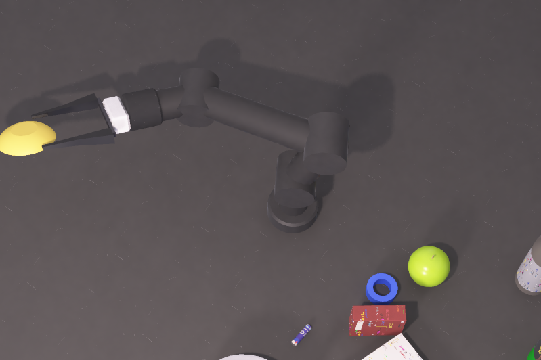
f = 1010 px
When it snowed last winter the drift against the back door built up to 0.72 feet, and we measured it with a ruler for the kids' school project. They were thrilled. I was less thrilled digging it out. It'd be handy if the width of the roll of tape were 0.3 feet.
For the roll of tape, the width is 0.2 feet.
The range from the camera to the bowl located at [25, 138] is 5.4 feet.
